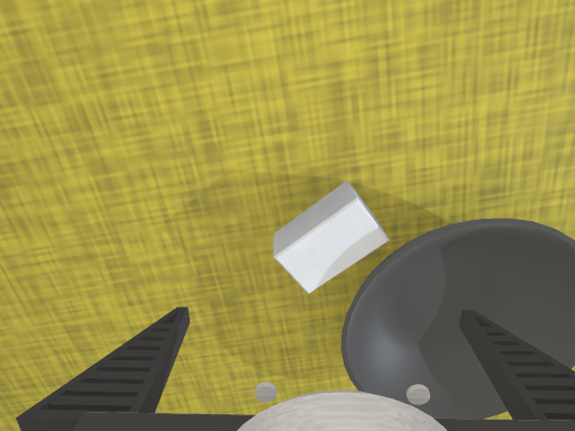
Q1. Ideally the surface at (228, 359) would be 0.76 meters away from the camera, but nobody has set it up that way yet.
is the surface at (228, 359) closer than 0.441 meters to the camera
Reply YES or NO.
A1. YES.

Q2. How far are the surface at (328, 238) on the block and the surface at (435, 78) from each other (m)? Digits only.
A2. 0.101

